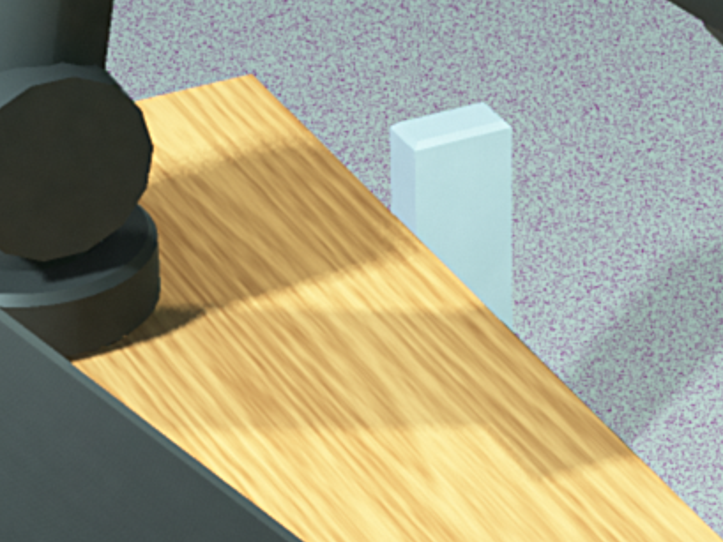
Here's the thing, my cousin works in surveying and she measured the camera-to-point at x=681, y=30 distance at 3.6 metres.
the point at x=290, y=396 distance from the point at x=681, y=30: 1.8 metres
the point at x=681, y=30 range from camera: 3.6 metres
